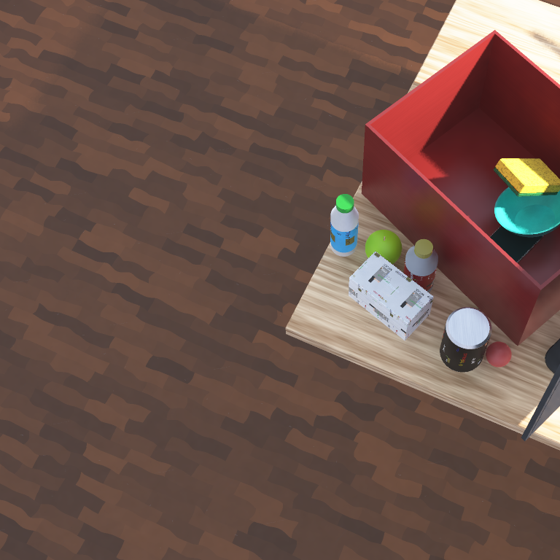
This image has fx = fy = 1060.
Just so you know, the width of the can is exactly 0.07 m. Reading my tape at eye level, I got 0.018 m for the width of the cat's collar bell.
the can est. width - 0.07 m.
